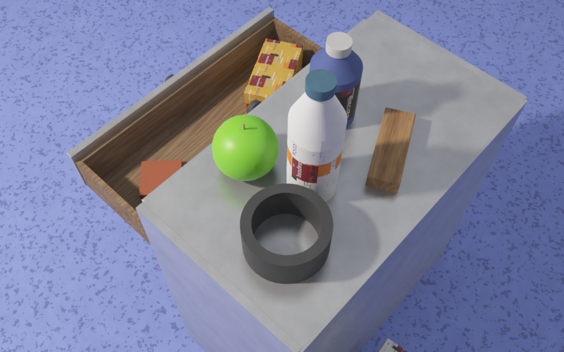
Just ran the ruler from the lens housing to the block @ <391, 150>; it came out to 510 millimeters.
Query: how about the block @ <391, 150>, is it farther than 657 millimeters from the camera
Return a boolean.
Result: False
